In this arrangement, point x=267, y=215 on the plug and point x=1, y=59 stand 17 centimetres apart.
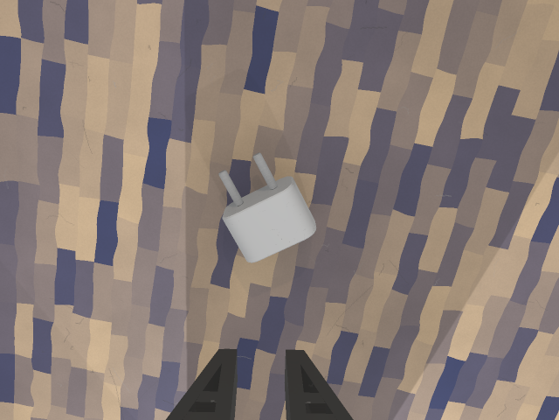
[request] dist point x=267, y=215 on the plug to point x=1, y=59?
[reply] No need to estimate: it's 17 centimetres.
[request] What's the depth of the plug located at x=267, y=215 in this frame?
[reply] The depth is 26.7 centimetres.
